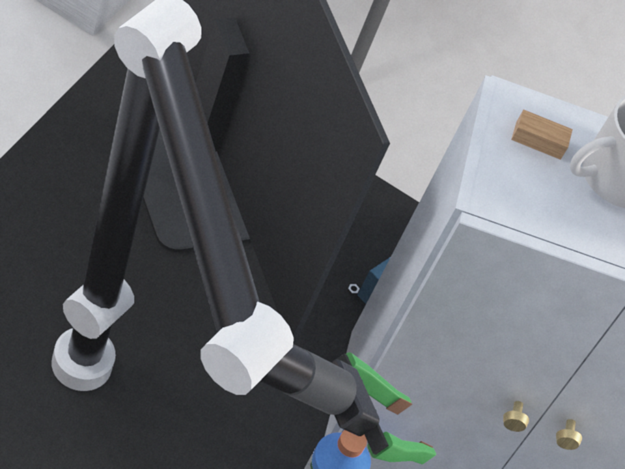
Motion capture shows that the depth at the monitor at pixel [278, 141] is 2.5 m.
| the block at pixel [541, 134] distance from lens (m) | 2.16 |
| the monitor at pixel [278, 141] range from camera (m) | 2.5 |
